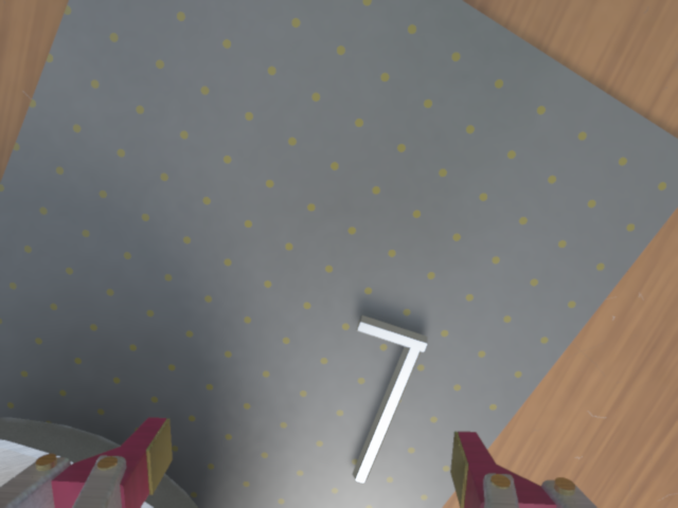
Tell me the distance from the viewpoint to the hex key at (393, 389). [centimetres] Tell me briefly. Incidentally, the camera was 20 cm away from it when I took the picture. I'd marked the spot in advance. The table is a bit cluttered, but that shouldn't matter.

20 cm.

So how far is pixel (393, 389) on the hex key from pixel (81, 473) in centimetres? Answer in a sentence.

It comes to 11.7 cm.

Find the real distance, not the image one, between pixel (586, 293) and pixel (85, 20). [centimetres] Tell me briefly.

Straight line: 21.2 cm.

